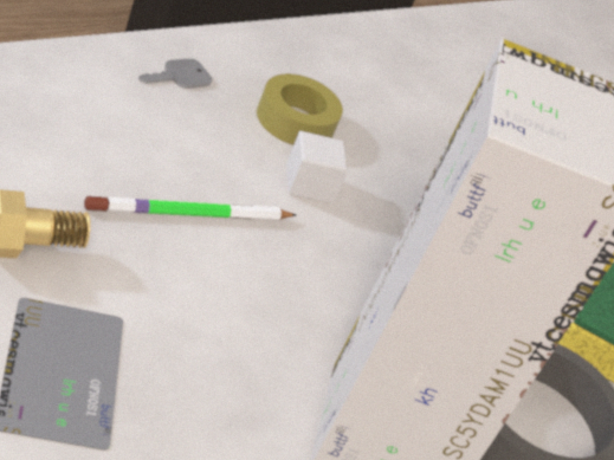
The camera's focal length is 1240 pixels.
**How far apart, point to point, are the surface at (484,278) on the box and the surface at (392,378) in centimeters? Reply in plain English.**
Roughly 7.3 cm in a straight line.

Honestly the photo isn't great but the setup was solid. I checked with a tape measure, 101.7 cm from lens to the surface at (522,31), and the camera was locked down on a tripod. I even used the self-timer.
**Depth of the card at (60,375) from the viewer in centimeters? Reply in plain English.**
The depth is 59.4 cm.

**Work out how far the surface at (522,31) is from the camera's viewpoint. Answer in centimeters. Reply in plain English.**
From what you told me, 101.7 cm.

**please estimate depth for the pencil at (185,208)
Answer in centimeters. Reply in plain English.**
That's 70.5 cm.

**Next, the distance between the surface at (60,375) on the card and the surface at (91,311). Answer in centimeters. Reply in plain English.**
I get 4.7 cm.

